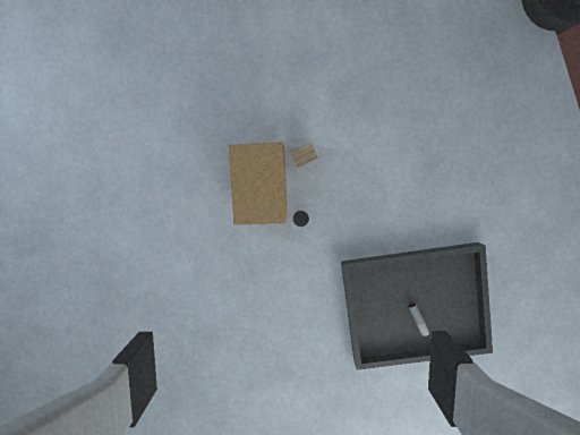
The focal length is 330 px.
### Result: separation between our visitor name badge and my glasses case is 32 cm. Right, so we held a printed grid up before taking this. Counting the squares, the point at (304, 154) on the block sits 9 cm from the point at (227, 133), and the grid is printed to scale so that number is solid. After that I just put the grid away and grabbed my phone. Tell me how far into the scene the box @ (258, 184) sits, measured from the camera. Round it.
Around 31 cm.

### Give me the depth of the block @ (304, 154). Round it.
Around 34 cm.

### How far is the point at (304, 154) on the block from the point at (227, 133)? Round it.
9 cm.

